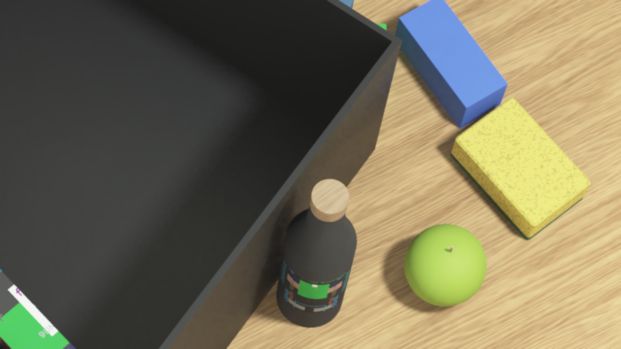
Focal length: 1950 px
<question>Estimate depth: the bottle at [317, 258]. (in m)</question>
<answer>1.6 metres</answer>
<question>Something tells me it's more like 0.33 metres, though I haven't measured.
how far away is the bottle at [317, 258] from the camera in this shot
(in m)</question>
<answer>1.6 metres</answer>
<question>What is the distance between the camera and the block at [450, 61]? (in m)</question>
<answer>1.81 metres</answer>
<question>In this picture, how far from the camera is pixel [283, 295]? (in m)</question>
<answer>1.71 metres</answer>
